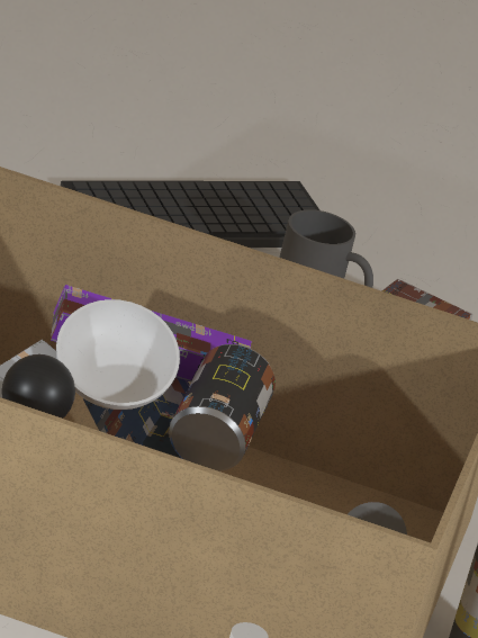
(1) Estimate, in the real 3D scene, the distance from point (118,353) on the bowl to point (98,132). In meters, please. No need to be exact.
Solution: About 0.8 meters, straight-line.
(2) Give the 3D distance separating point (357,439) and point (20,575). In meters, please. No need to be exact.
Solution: Around 0.5 meters.
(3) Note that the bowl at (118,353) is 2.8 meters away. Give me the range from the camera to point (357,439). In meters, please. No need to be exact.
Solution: The camera is 3 meters from point (357,439).
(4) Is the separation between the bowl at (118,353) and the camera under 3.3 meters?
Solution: Yes.
